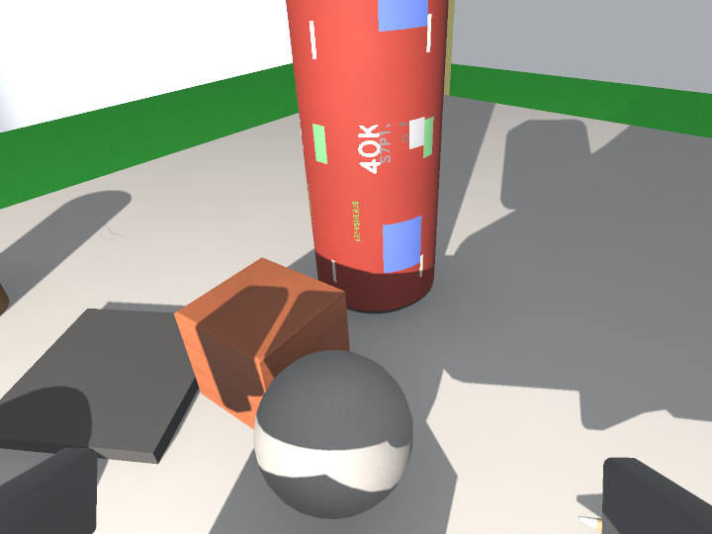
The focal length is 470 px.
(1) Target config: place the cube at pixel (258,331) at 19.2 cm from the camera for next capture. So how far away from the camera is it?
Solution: 13.8 cm from the camera.
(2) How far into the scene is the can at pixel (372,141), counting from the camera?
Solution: Roughly 15.5 cm from the viewpoint.
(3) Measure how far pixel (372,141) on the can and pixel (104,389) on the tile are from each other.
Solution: Just about 12.6 cm.
